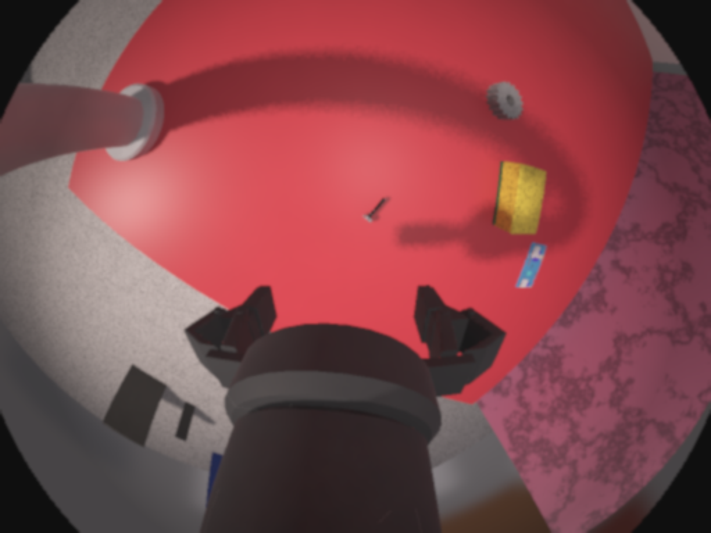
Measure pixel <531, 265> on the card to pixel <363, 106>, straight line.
37.2 cm
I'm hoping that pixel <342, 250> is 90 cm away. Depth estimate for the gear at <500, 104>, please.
20.2 cm
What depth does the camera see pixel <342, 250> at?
27 cm
